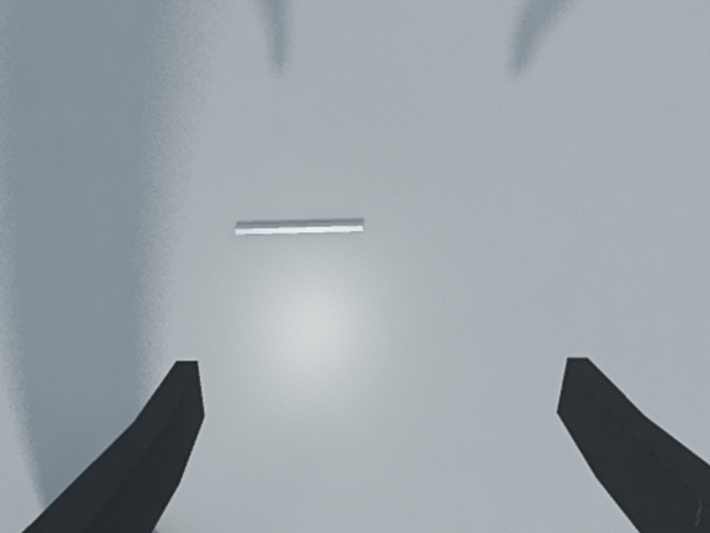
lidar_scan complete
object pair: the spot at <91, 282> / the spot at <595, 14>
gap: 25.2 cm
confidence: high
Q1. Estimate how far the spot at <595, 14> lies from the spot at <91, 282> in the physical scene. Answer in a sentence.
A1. The segment joining the spot at <91, 282> and the spot at <595, 14> has a length of 25.2 cm.

